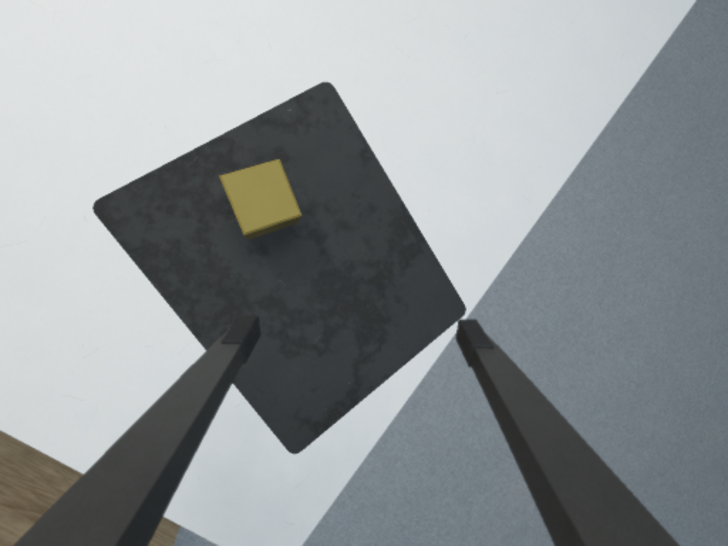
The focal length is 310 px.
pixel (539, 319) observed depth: 1.197 m
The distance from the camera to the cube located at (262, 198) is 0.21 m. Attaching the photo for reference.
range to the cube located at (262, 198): 0.21 m
